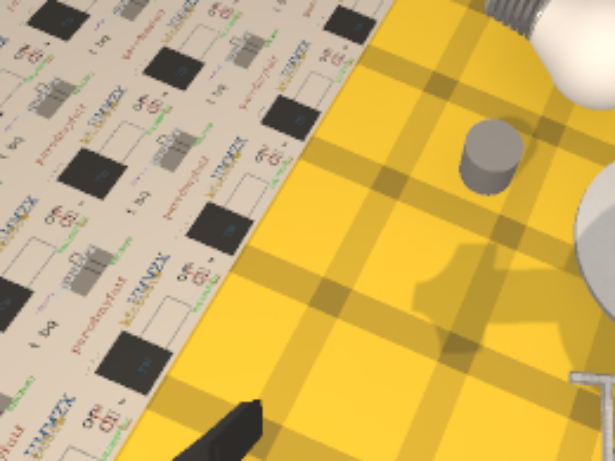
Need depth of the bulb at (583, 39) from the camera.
Looks like 232 millimetres.
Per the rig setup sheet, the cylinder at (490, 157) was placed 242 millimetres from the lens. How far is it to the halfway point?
It works out to 121 millimetres.
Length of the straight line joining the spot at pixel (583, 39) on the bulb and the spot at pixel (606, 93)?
I get 26 millimetres.
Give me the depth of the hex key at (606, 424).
219 millimetres.
